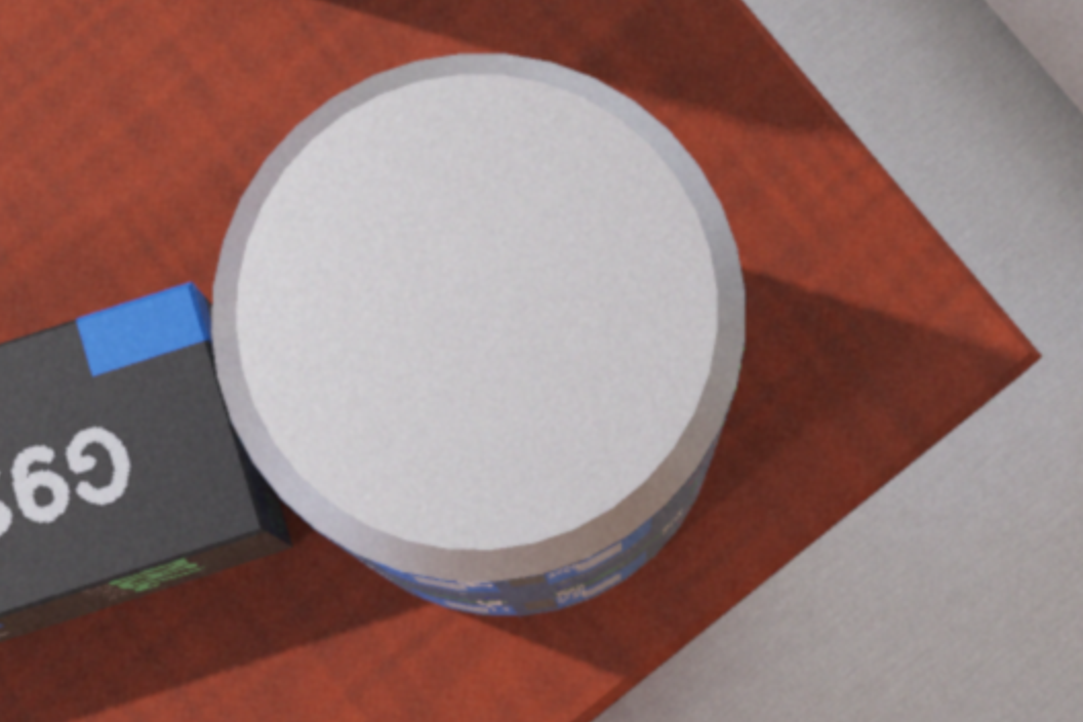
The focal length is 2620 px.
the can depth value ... 14.1 in
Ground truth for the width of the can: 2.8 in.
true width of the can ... 2.8 in
